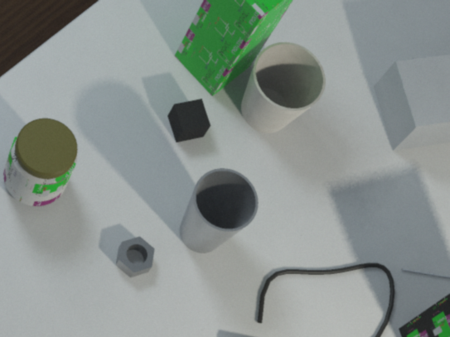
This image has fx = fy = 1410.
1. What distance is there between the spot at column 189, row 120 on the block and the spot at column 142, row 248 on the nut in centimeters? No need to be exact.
16 cm
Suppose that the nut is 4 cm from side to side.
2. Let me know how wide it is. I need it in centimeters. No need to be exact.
4 cm
